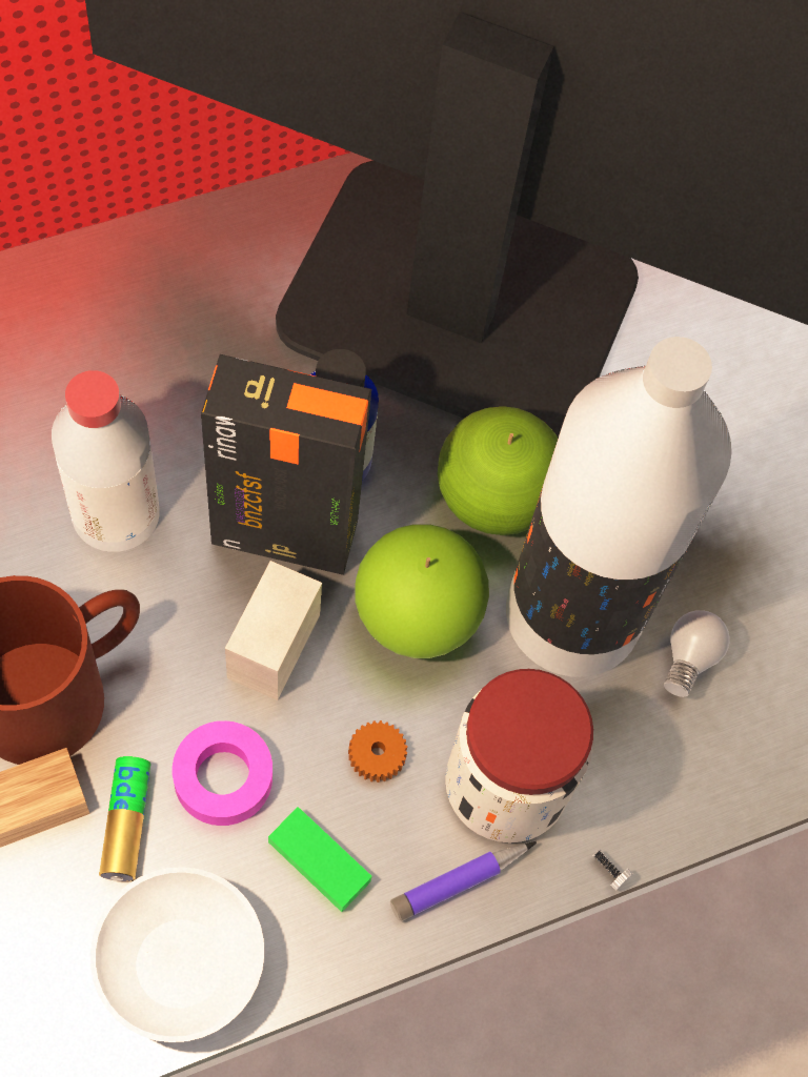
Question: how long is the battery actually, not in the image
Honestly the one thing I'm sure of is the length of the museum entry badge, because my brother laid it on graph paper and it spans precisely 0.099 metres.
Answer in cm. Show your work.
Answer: Depth ~ 98.0 cm
Opposite edges: (116, 879), (133, 756)
Span in pixels = sqrt((133 - 116)**2 + (879 - 756)**2) = 124 px
Focal length ~ 1680 px
Actual span = depth * span in pixels / focal length = 98.0 * 124 / 1680 = 7.2 cm
